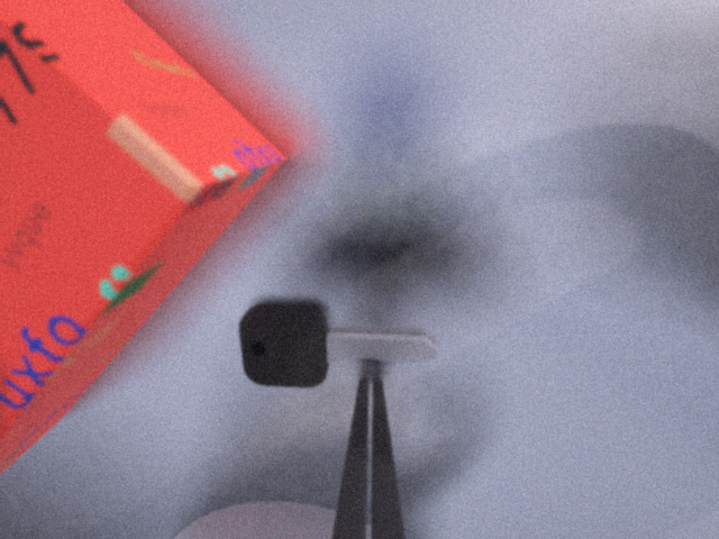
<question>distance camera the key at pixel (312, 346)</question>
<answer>Approximately 93 millimeters.</answer>
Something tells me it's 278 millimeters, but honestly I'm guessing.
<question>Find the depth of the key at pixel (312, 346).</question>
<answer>Approximately 93 millimeters.</answer>
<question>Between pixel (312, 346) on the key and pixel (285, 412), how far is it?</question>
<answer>Approximately 24 millimeters.</answer>
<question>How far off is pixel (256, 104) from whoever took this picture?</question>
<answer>Approximately 79 millimeters.</answer>
